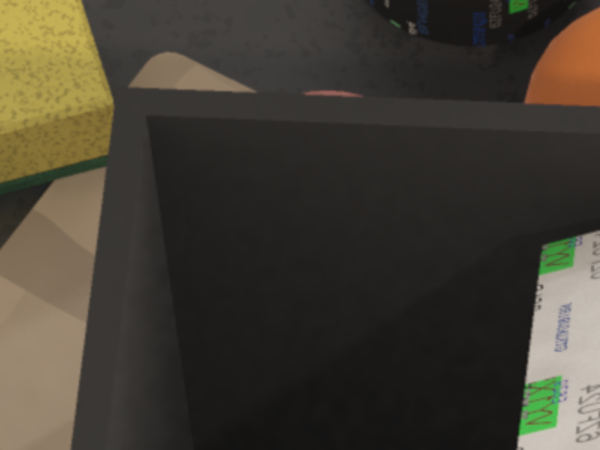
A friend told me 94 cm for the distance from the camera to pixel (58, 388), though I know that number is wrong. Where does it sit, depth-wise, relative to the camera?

113.5 cm

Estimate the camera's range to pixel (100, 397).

87.8 cm

